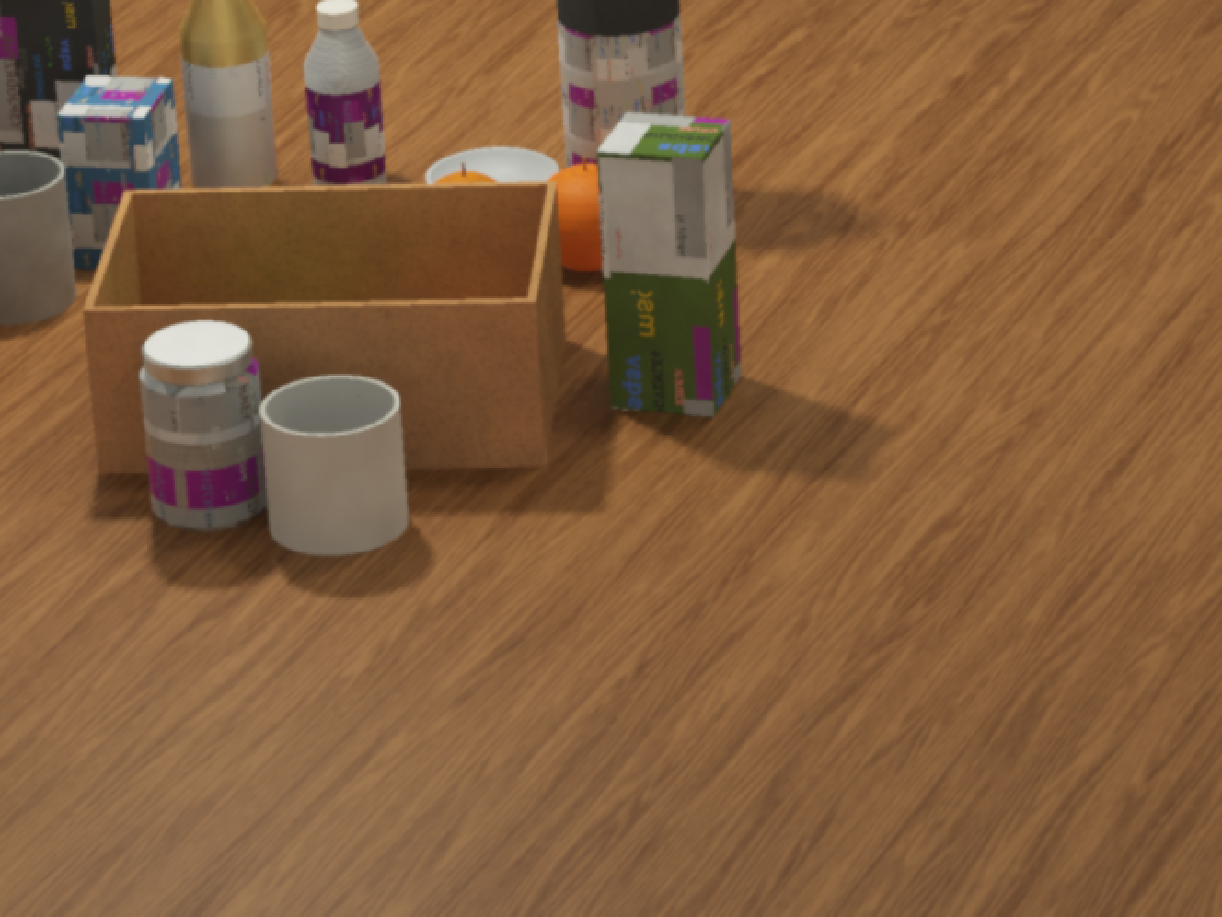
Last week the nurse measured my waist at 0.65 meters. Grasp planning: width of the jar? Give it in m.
0.07 meters wide.
